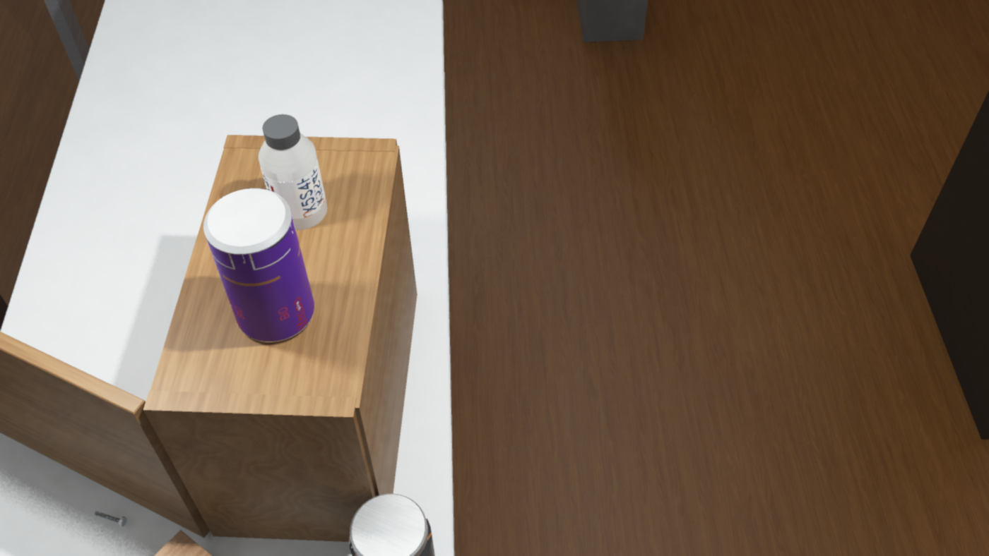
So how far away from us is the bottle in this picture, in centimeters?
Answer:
Around 86.3 cm.
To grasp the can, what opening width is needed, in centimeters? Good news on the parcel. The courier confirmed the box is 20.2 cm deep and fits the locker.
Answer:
It measures about 6.4 cm.
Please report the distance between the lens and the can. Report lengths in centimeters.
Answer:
76.2 cm.
